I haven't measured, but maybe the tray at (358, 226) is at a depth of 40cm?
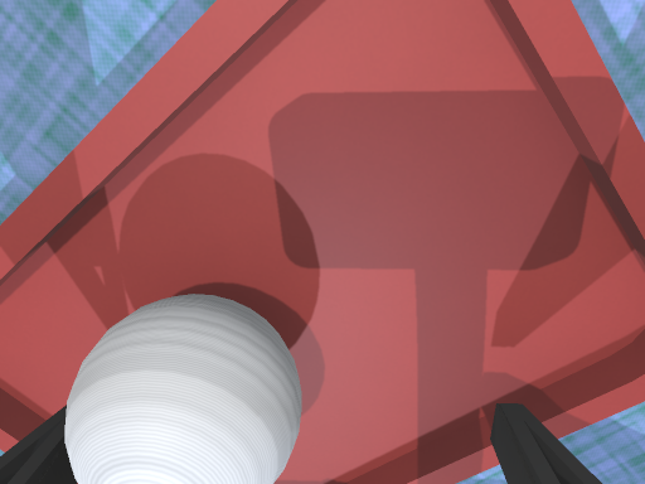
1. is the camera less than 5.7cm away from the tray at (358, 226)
no
